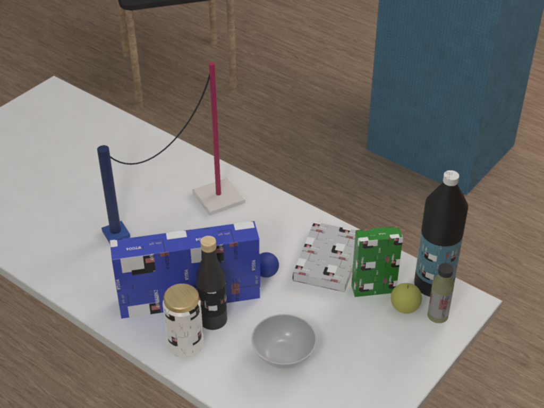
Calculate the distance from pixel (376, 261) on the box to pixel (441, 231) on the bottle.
around 0.15 m

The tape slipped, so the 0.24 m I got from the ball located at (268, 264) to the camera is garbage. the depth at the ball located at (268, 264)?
around 2.04 m

